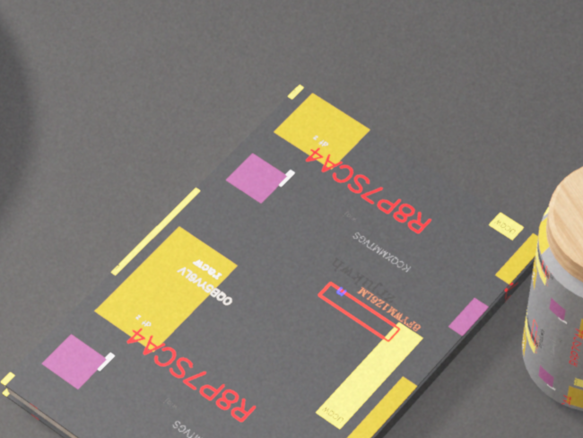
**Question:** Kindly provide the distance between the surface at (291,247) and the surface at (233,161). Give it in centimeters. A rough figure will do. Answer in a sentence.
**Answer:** From the surface at (291,247) to the surface at (233,161) it is 6 centimeters.

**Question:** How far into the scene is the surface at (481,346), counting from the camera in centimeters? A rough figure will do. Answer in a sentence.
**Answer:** The distance from the camera to the surface at (481,346) is 129 centimeters.

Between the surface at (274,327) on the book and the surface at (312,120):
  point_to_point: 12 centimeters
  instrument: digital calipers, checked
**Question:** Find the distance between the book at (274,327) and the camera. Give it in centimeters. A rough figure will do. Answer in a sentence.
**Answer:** Seen from the camera, the book at (274,327) lies at a depth of 126 centimeters.

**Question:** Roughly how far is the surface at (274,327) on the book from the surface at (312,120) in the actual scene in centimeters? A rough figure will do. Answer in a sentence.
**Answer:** The distance from the surface at (274,327) on the book to the surface at (312,120) is 12 centimeters.

